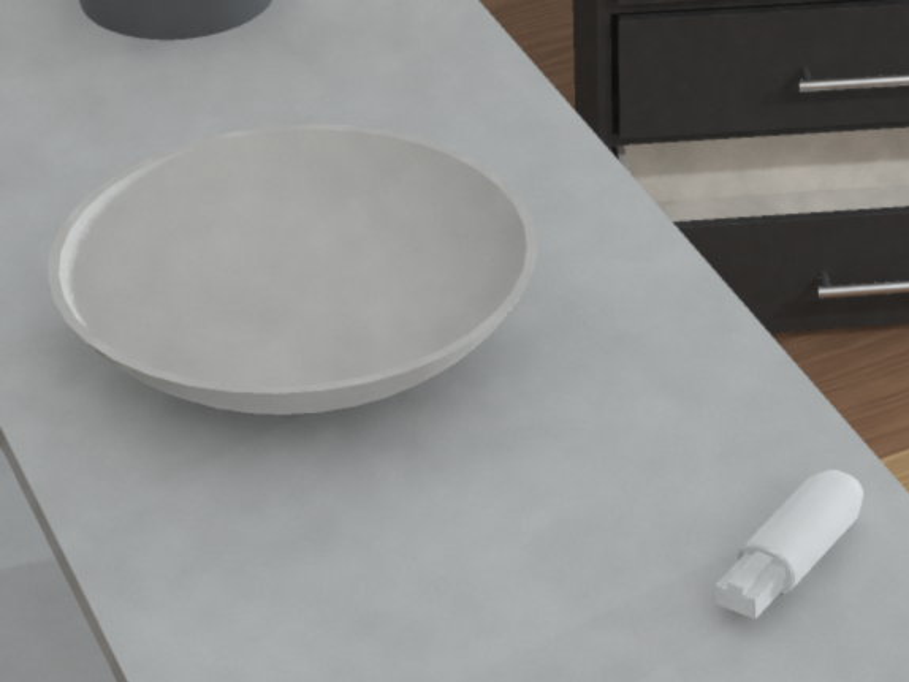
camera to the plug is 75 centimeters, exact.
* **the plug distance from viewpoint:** 75 centimeters
